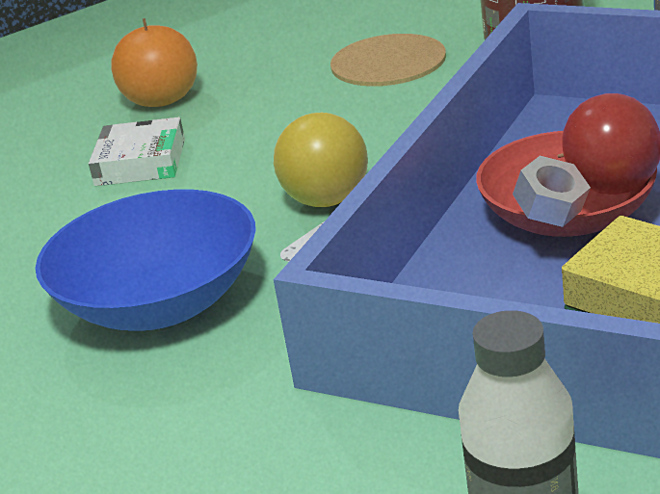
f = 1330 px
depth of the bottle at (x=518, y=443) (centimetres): 56.2
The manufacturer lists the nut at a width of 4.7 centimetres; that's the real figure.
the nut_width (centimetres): 4.7
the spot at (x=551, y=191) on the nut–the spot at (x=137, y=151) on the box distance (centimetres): 39.1
